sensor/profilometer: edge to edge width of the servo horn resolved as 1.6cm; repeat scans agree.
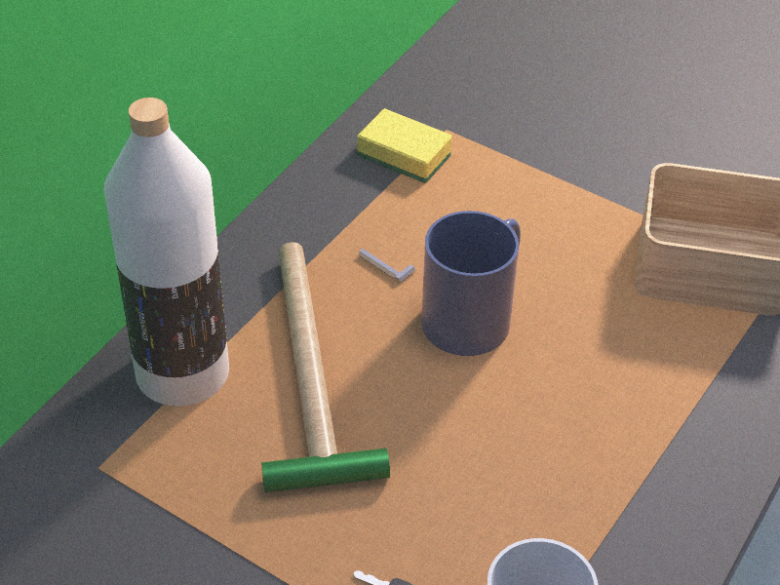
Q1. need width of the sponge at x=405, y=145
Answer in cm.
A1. 6.1

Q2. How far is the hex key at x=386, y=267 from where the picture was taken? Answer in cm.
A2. 144.1

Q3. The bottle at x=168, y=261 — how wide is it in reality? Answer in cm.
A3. 8.5

